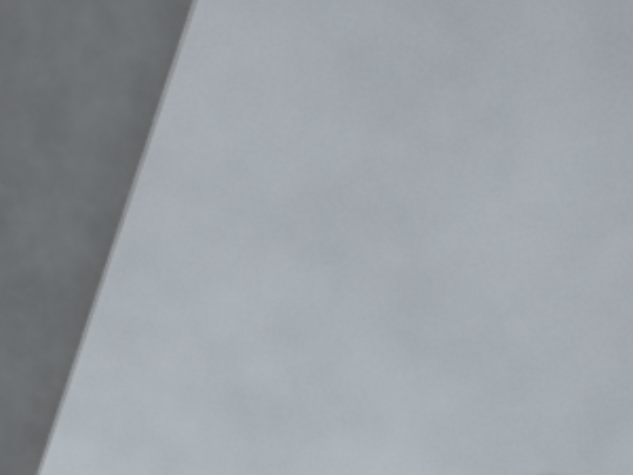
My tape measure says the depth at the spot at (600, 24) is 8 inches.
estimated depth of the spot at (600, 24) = 8 inches
